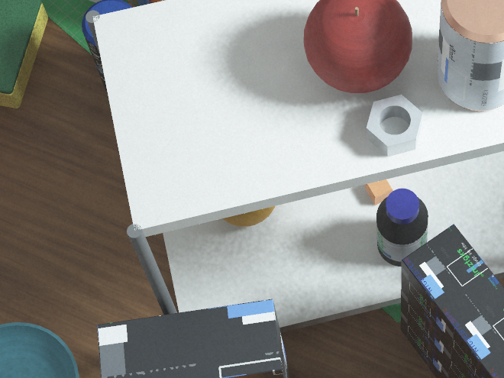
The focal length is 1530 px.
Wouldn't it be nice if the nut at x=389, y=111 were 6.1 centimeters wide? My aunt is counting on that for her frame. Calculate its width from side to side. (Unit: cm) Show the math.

Depth ≈ 115.3 cm
Opposite edges: (368, 118), (419, 132)
Span in pixels = √((419 − 368)² + (132 − 118)²) = 53 px
True span = depth × span in pixels / focal length = 115.3 × 53 / 1530 = 4.0 cm
